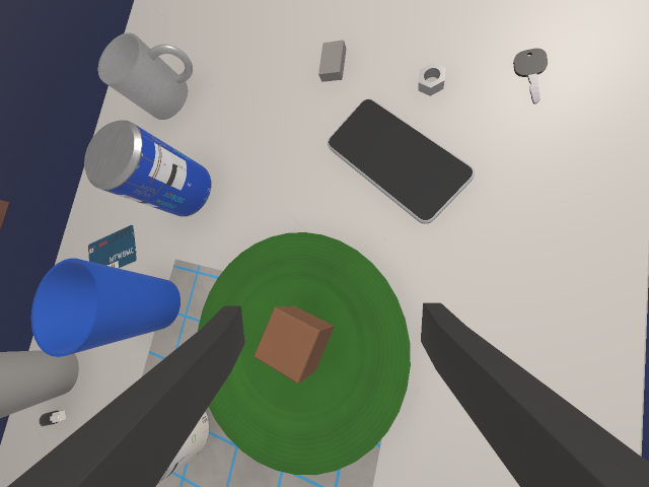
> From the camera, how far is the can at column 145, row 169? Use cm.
Around 28.9 centimeters.
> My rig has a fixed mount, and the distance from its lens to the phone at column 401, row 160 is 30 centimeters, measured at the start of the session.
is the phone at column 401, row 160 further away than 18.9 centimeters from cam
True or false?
True.
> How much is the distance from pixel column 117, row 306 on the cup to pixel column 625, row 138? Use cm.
Around 47.7 centimeters.
